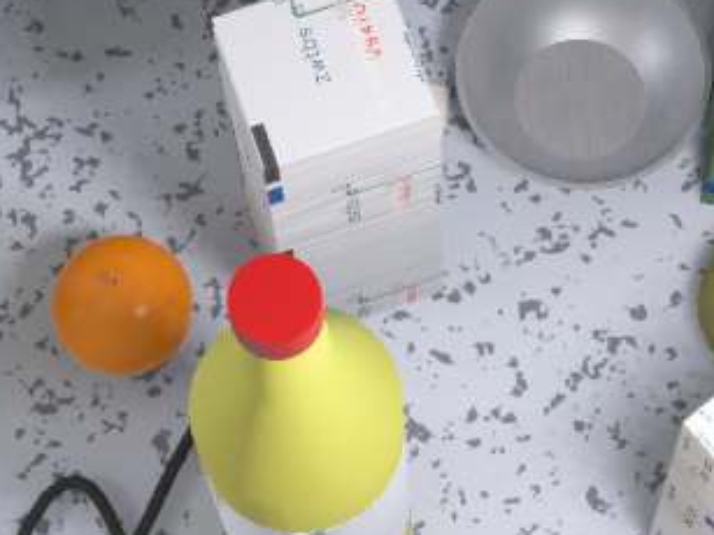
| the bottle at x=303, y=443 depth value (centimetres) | 86 |
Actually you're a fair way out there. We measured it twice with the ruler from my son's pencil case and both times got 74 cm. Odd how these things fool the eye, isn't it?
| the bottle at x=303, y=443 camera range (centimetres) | 74 |
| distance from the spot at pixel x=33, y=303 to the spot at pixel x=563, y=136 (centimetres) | 21 |
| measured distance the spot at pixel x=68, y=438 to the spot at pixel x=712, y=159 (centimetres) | 26 |
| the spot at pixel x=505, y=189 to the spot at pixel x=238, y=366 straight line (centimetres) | 26 |
